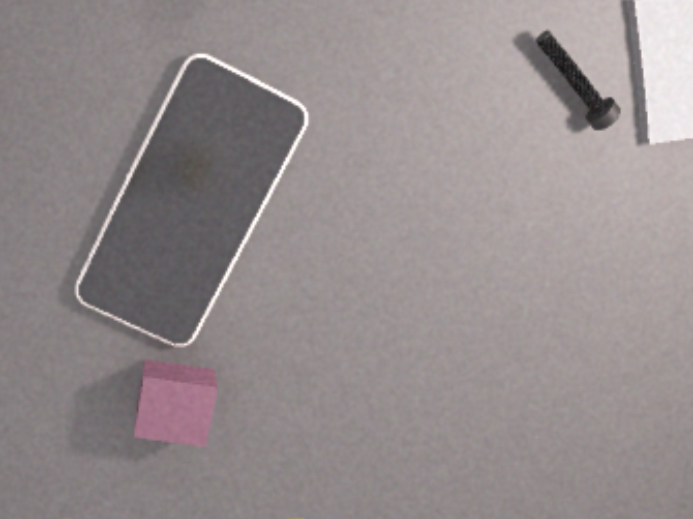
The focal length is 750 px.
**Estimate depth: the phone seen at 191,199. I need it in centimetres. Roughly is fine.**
Roughly 42 cm.

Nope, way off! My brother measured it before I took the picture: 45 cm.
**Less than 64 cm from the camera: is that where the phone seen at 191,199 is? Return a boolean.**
True

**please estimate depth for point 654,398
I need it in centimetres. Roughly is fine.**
Roughly 58 cm.

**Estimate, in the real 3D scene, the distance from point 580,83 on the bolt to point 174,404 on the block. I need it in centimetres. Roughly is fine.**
Roughly 34 cm.

